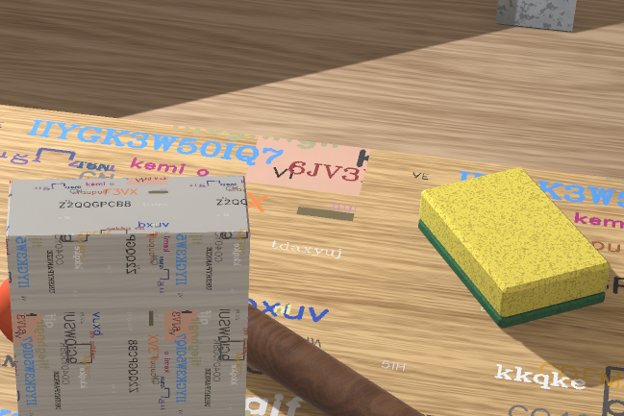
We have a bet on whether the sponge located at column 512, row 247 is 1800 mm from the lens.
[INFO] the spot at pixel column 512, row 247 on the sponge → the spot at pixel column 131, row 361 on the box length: 278 mm
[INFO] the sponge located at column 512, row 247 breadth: 64 mm
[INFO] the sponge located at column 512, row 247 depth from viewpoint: 978 mm
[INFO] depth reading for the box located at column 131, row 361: 780 mm
